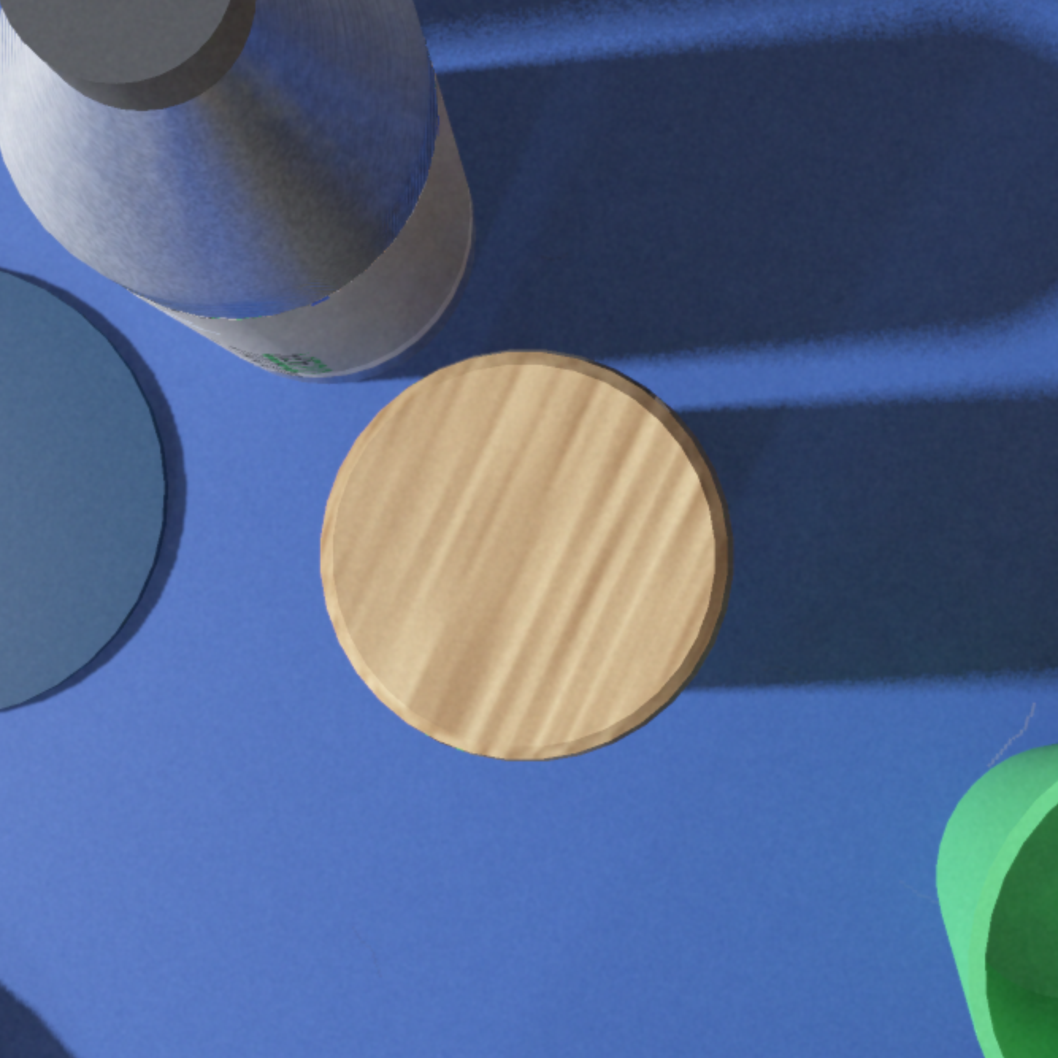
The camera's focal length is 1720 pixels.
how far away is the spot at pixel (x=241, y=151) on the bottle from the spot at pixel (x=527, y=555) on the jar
69 millimeters.
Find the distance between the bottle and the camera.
241 millimeters.
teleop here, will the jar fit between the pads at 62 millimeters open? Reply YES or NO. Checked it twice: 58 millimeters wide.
YES.
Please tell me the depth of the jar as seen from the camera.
243 millimeters.
